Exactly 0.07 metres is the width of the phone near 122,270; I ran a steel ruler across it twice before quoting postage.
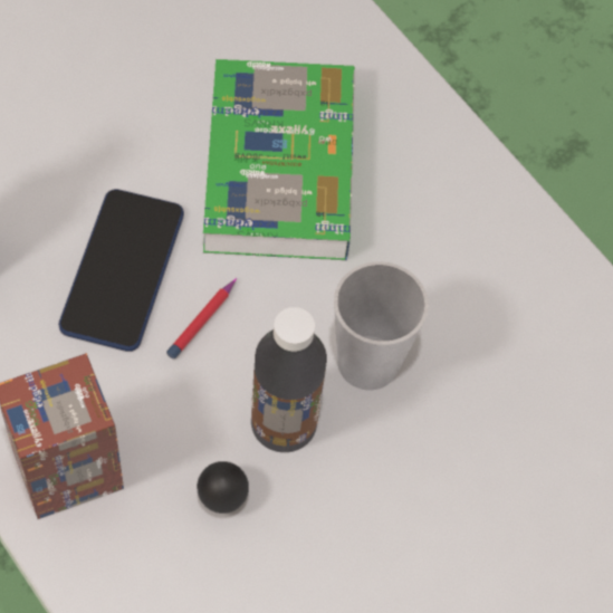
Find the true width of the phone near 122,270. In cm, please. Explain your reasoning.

Actual span ~ 7.0 cm (as stated)
Answer: 7.0 cm
